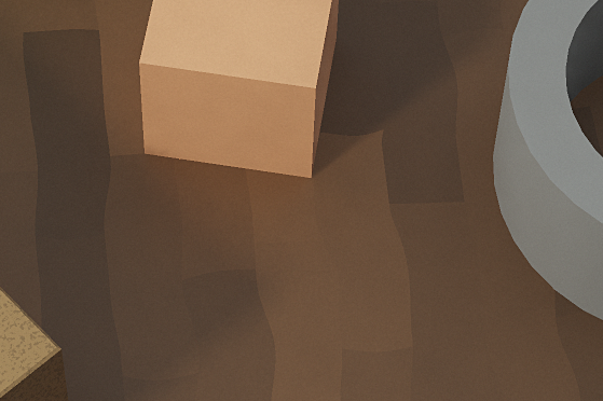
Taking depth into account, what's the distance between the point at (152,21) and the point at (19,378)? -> 11.4 cm
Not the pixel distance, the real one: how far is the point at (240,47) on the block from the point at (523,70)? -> 7.6 cm
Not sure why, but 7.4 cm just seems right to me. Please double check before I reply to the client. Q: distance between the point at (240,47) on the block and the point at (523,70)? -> 7.6 cm
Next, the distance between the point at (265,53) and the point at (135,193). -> 6.2 cm
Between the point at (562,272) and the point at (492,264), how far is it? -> 2.3 cm
